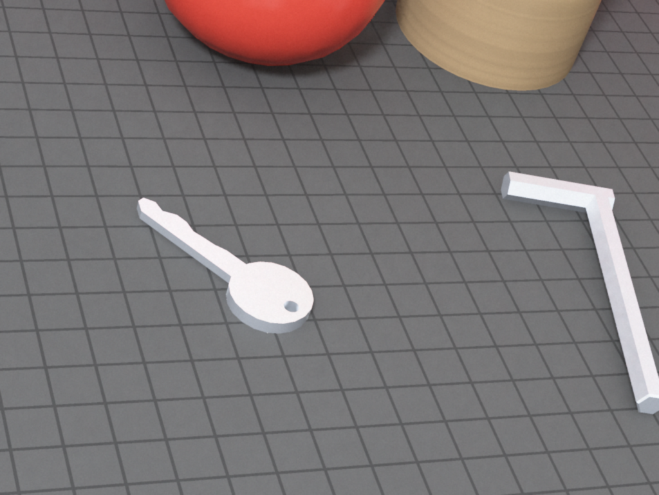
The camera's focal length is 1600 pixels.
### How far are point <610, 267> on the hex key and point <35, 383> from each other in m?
0.162 metres.

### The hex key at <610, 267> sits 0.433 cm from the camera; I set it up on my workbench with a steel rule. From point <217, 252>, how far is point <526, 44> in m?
0.135 metres.

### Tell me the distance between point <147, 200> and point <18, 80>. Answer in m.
0.057 metres.

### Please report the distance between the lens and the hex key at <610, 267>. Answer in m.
That 0.433 cm doesn't fit this picture. I'd estimate 0.433 metres.

